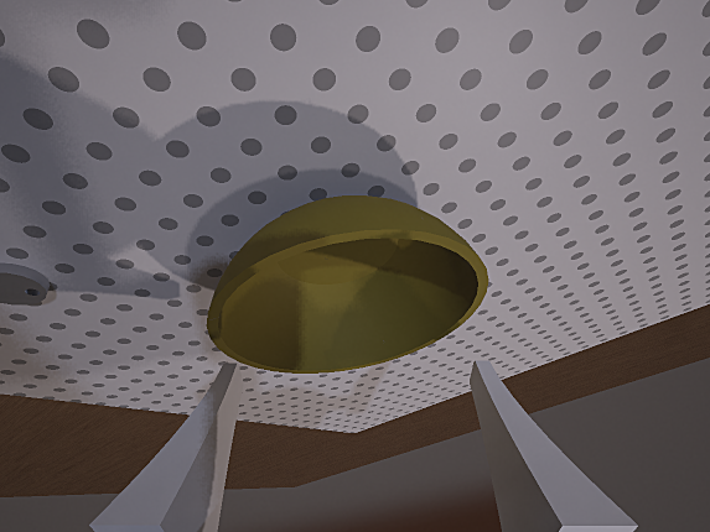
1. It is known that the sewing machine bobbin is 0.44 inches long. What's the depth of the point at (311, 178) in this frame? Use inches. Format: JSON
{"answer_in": 4.4}
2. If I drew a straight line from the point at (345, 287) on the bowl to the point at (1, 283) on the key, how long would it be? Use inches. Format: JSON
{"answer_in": 4.4}
